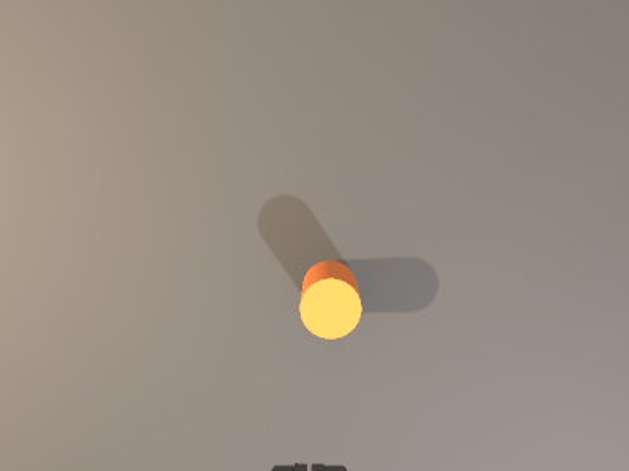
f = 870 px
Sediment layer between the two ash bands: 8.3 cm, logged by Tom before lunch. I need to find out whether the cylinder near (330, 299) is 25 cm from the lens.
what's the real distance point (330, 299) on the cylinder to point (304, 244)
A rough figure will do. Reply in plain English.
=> The 3D distance between point (330, 299) on the cylinder and point (304, 244) comes to 4 cm.
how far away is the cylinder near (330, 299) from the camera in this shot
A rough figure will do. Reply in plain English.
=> The camera is separated from the cylinder near (330, 299) by 27 cm.
